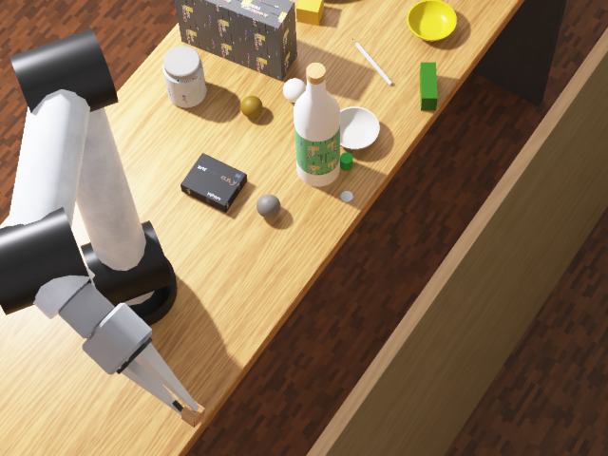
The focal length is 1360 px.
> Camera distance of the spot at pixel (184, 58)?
The spot at pixel (184, 58) sits about 7.8 feet away.
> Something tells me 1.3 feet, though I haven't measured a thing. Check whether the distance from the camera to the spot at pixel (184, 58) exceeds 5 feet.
yes
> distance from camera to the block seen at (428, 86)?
Roughly 7.9 feet from the viewpoint.
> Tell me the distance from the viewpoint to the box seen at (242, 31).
7.8 feet or so.
